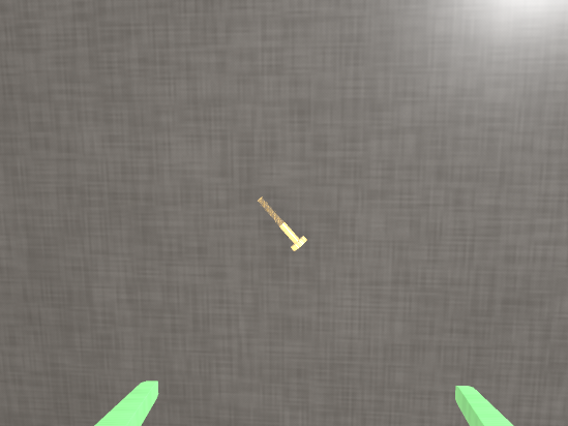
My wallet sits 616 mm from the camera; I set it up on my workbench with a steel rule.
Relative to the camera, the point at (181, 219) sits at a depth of 209 mm.
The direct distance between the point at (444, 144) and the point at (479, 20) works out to 47 mm.
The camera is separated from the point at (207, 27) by 196 mm.
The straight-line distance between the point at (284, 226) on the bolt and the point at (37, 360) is 132 mm.
